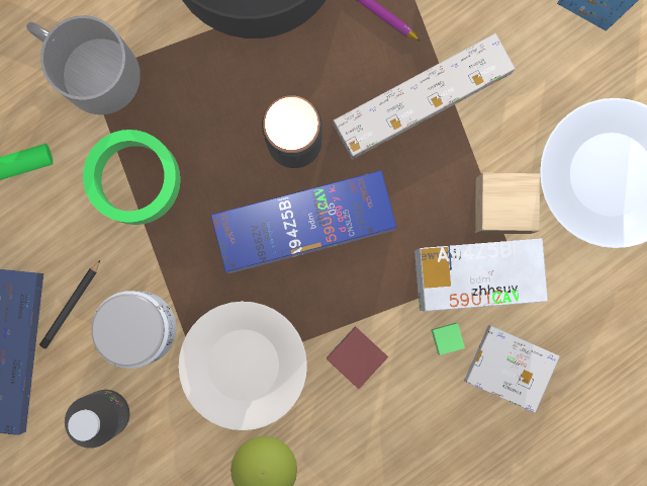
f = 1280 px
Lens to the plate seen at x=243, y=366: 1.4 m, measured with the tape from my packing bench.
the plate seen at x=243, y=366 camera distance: 1.4 m.
